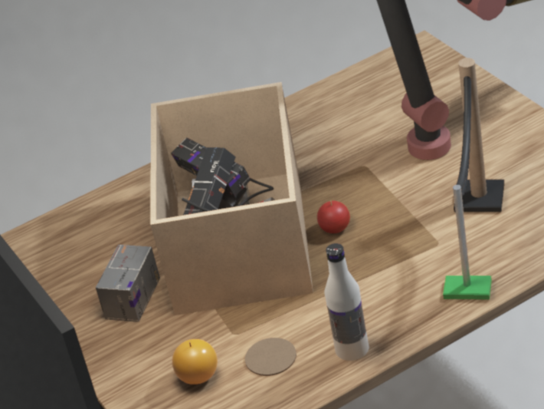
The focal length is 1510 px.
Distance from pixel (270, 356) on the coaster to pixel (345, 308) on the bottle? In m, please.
0.19 meters.
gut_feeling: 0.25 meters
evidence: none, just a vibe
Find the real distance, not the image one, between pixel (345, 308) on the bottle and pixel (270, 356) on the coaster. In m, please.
0.19 meters.
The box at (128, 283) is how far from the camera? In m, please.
2.78 meters.
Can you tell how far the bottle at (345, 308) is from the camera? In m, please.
2.57 meters.
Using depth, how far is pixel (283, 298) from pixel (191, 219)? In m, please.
0.25 meters.
